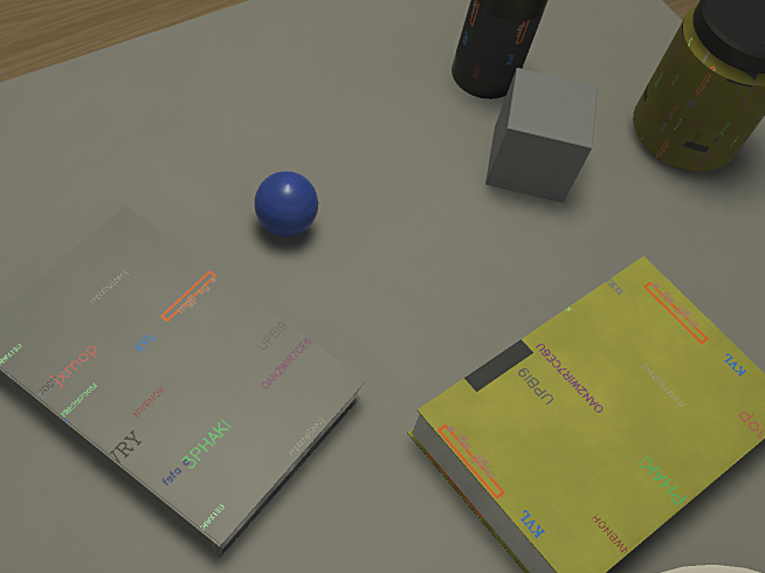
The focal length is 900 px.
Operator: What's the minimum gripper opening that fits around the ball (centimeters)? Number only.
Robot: 3.8
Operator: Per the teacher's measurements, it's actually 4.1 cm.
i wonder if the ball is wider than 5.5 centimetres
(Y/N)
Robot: N.
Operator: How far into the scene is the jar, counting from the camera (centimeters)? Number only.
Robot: 60.3
